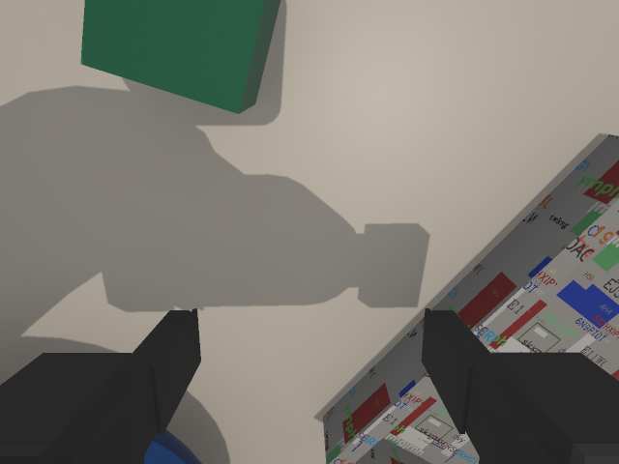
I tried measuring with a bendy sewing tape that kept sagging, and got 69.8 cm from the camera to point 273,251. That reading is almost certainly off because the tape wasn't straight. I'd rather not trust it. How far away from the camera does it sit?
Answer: The distance from the camera to point 273,251 is 12 cm.
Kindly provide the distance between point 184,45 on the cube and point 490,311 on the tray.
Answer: Between point 184,45 on the cube and point 490,311 on the tray, the distance is 10.4 cm.
